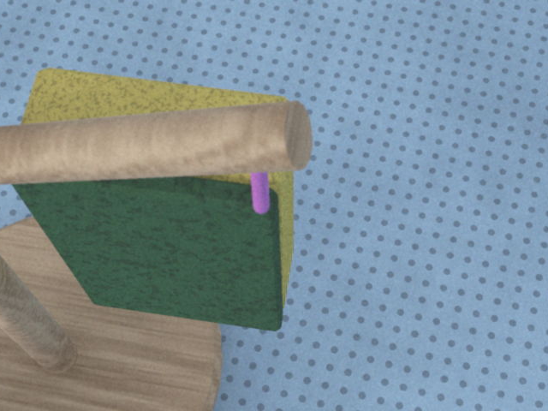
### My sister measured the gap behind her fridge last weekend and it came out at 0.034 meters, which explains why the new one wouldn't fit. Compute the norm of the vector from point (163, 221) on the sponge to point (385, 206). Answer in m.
0.226 meters

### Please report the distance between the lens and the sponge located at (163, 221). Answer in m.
0.206 meters

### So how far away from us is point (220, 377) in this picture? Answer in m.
0.378 meters

